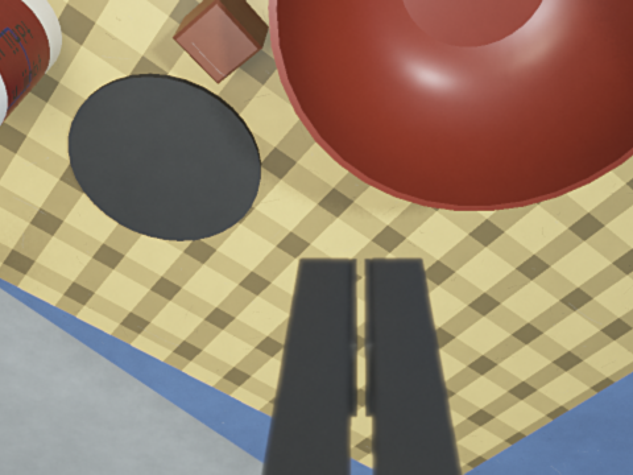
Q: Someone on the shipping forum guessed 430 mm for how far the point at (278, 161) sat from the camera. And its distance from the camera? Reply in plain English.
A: It's 360 mm away.
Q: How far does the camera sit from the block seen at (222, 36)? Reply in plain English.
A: Approximately 292 mm.
